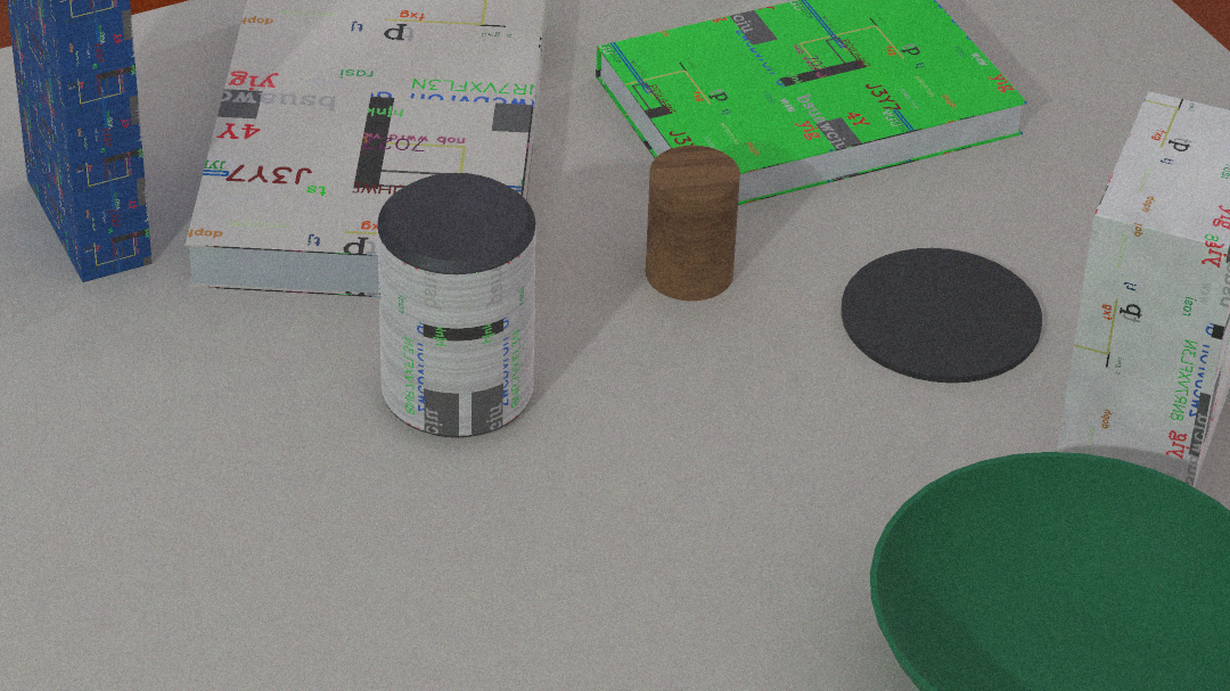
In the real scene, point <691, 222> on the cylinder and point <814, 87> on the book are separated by 0.2 meters, point to point.
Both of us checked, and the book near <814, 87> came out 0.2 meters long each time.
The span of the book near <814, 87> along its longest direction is 0.2 meters.
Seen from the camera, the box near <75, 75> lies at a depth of 1.5 meters.
